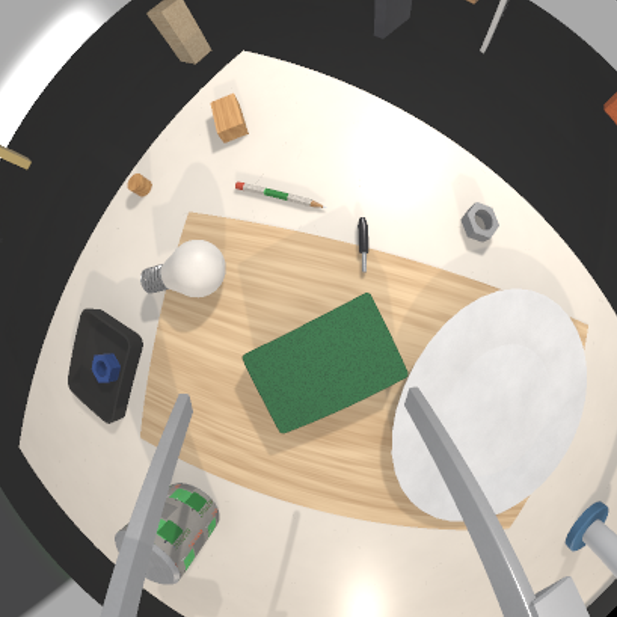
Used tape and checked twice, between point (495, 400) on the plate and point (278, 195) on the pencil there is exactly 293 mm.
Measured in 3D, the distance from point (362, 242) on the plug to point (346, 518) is 282 mm.
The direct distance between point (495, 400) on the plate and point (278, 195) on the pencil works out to 293 mm.
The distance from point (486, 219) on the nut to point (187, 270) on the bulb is 281 mm.
